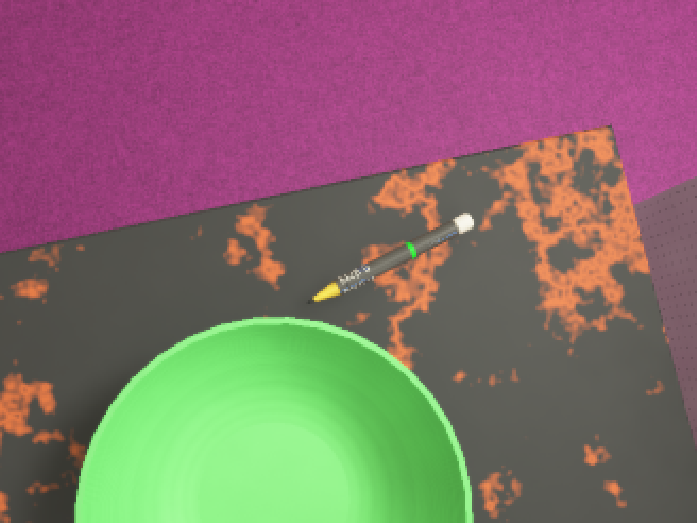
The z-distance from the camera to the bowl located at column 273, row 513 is 13 inches.
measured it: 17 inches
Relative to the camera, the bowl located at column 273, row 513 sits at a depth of 17 inches.
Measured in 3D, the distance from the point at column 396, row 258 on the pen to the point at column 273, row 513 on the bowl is 8 inches.
